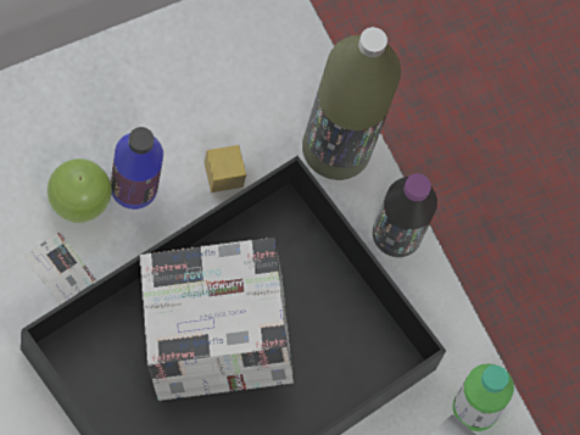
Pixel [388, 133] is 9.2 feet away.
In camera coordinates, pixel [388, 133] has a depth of 9.2 feet.
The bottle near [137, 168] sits 6.9 feet from the camera.
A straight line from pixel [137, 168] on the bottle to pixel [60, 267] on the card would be 0.4 feet long.
